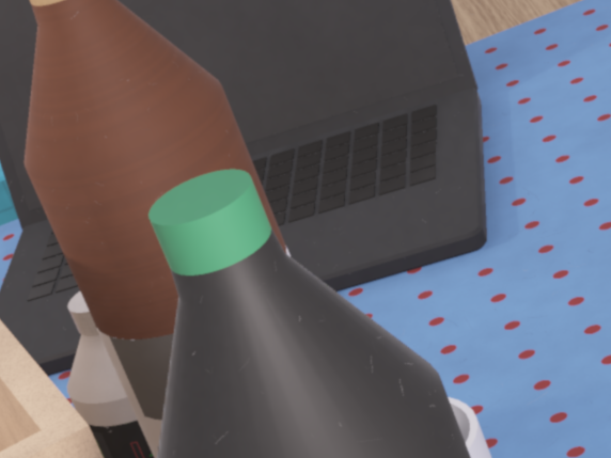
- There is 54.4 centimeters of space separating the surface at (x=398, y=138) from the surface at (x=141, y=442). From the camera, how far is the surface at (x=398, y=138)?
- 185 centimeters
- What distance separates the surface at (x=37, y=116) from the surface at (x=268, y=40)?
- 73.3 centimeters
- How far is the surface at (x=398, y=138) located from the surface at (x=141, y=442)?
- 54.4 centimeters
